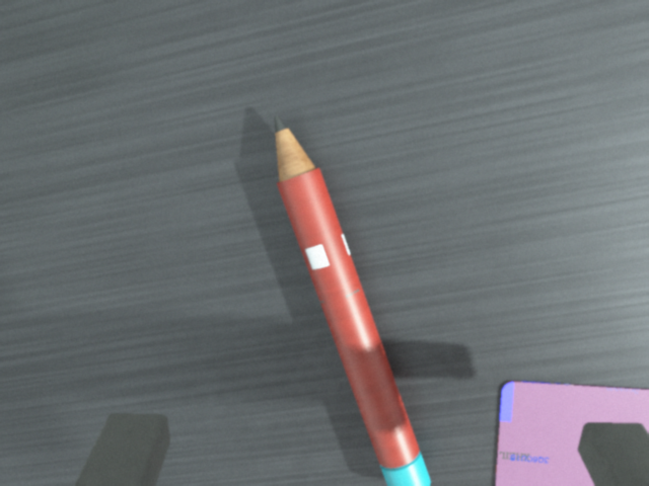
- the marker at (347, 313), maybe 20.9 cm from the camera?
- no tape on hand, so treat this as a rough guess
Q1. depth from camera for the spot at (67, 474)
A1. 18.7 cm

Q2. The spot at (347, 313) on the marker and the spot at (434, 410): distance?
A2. 4 cm

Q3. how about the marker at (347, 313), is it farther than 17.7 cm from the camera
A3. no

